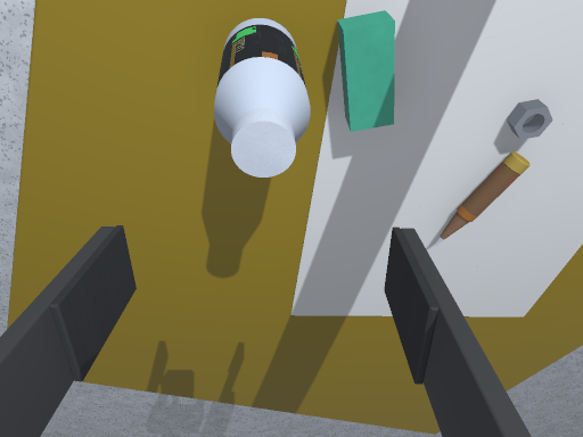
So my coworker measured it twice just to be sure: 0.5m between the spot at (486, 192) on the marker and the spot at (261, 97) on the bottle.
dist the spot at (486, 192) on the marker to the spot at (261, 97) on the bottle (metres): 0.5
